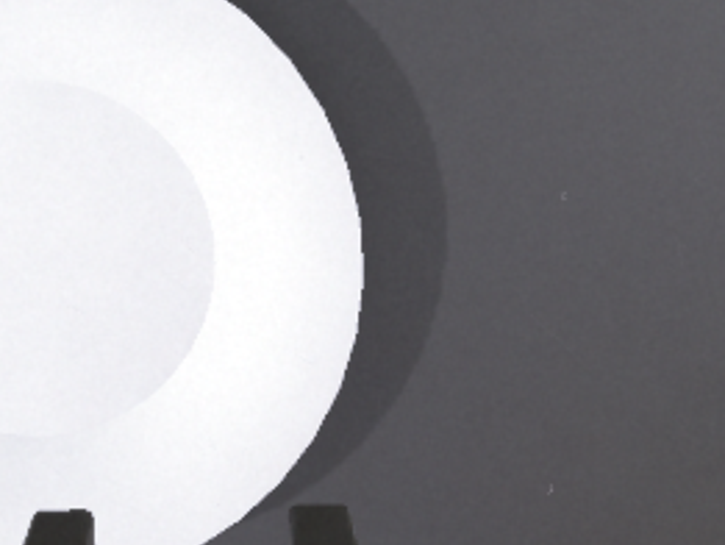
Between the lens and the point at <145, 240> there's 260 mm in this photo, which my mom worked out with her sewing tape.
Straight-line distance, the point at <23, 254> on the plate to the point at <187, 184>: 44 mm.
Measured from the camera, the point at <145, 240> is 260 mm away.
